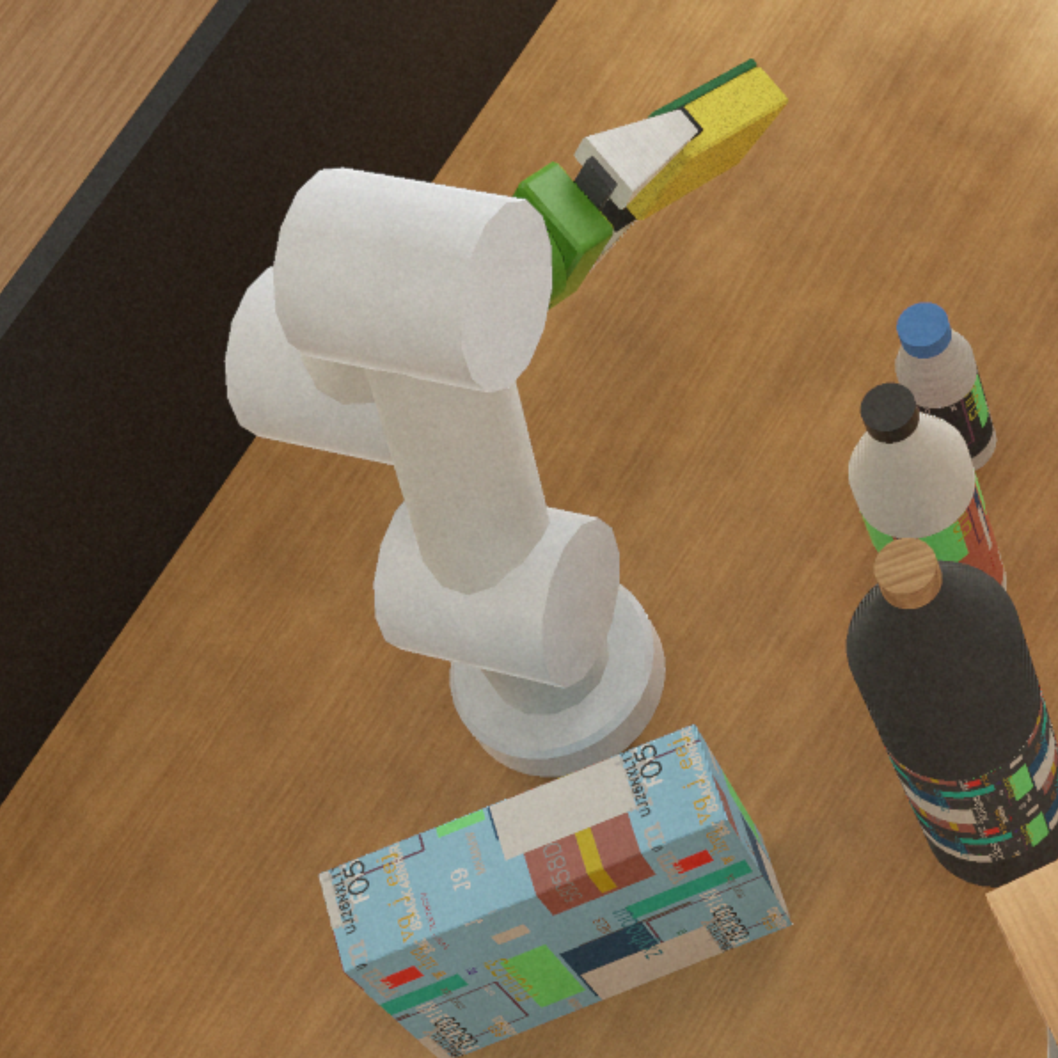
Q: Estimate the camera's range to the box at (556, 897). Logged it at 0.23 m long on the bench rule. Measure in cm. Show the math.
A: Real size ≈ 23.0 cm (from the question)
Edges: (352, 980), (751, 821)
Apparent size = √((751 − 352)² + (980 − 821)²) = 430 px
Focal length ≈ 2630 px
Distance = focal length × real size ÷ apparent size = 2630 × 23.0 ÷ 430 = 140.7 cm
